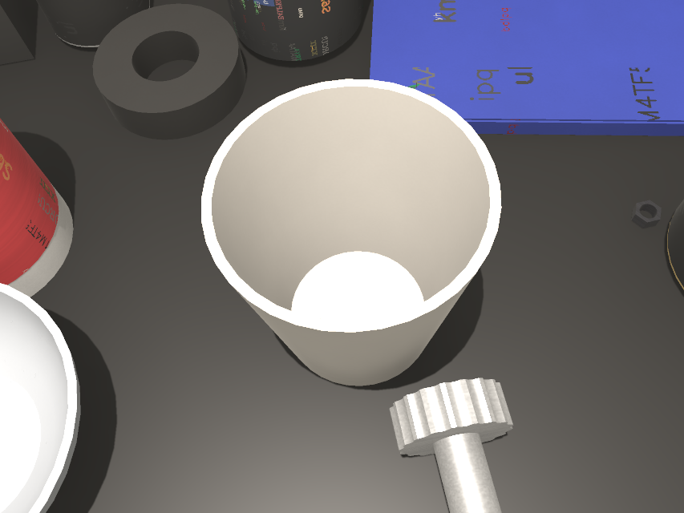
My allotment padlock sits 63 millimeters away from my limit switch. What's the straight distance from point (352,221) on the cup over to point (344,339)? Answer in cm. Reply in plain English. Around 8.9 centimetres.
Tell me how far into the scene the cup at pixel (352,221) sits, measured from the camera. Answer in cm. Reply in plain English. 25.3 centimetres, roughly.
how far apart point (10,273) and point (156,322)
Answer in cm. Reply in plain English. Roughly 5.9 centimetres.
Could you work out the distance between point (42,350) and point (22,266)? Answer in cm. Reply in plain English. 3.8 centimetres
